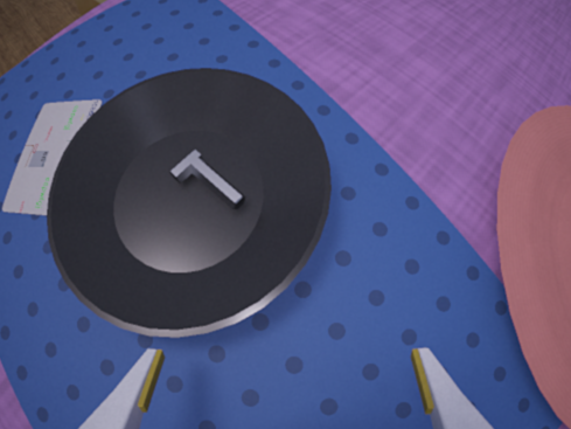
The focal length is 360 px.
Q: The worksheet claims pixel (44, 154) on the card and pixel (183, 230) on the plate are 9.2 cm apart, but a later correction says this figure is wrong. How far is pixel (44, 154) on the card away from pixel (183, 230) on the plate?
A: Roughly 12 cm.
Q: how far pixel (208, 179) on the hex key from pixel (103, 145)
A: Roughly 7 cm.
